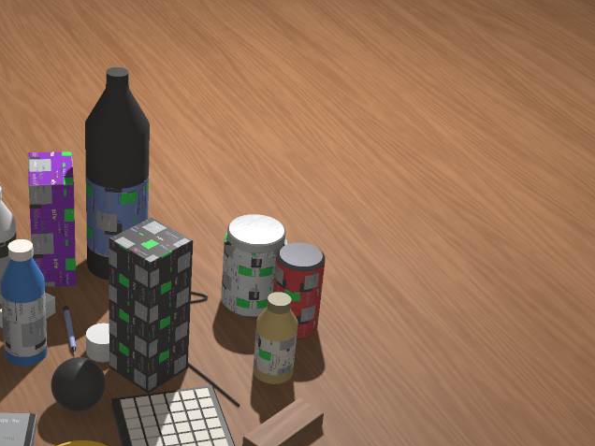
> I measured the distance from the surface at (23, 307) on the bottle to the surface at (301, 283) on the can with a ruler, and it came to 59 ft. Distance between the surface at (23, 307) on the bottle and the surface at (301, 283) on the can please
That 59 ft doesn't fit this picture. I'd estimate 1.2 ft.
